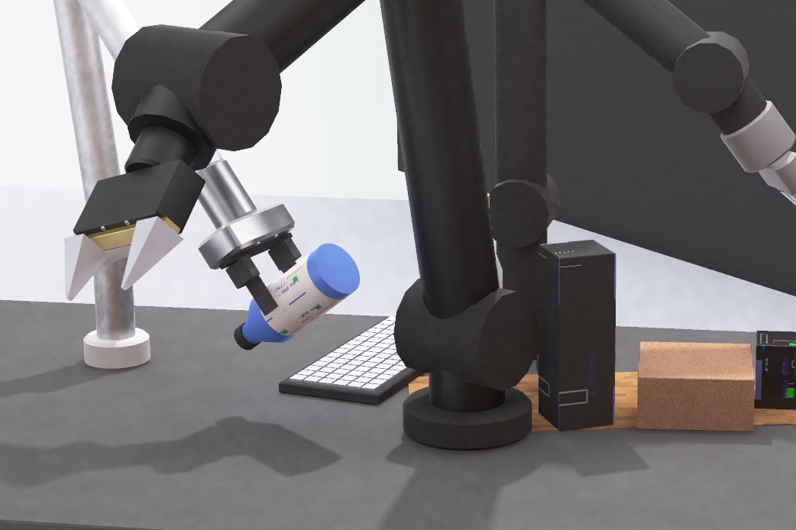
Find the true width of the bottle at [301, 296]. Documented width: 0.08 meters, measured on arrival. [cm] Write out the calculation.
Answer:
True size = 8.0 cm (as stated)
No estimate is needed, so the answer is 8.0 cm.
